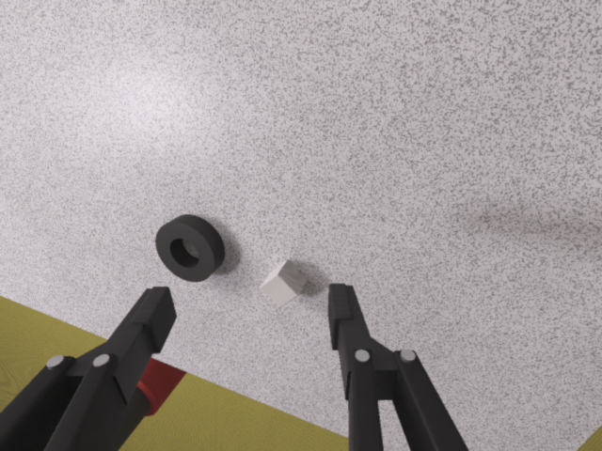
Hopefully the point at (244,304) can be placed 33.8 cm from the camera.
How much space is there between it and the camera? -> 32.4 cm
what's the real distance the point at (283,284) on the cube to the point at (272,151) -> 10.9 cm
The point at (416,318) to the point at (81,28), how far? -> 36.6 cm
